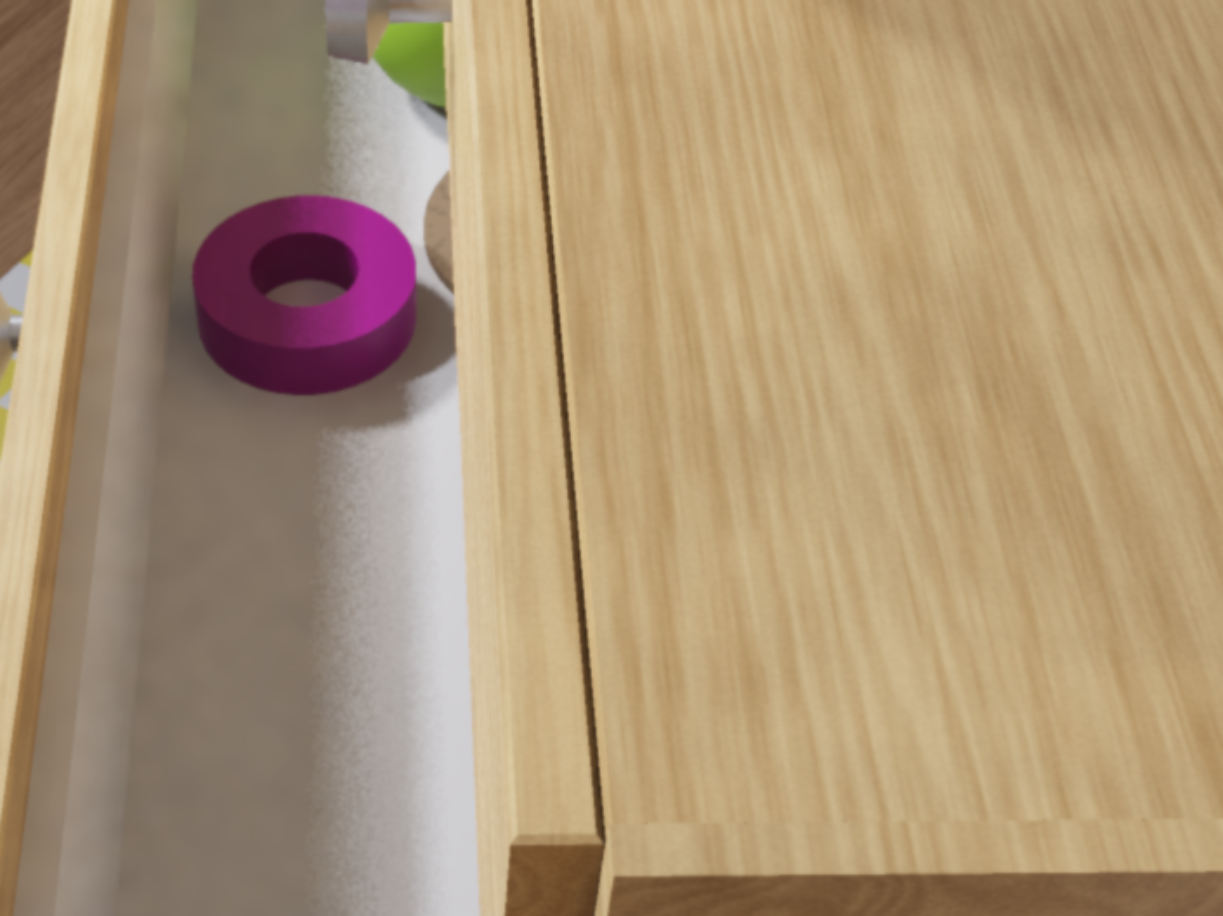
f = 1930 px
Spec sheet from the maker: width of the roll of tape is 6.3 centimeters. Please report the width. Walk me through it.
Real size ≈ 6.3 cm (your figure)
No estimate is needed, so the answer is 6.3 cm.
